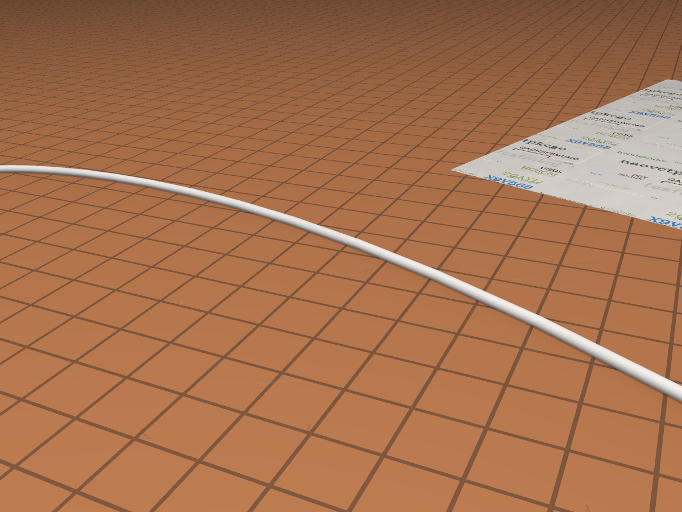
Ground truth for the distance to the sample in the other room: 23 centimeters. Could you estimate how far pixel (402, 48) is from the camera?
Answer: 74.9 centimeters from the camera.
